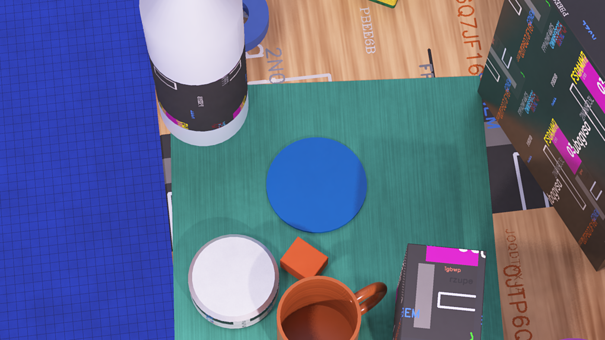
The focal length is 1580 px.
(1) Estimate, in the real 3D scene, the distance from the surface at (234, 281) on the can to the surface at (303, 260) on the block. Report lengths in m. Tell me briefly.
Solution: About 0.07m.
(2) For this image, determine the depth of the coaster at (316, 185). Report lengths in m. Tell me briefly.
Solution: About 1.54m from the camera.
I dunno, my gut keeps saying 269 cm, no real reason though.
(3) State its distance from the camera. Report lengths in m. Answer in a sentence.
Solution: It's roughly 1.54m from the lens.
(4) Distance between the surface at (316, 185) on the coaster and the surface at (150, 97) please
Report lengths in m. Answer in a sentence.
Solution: I'd say 1m.
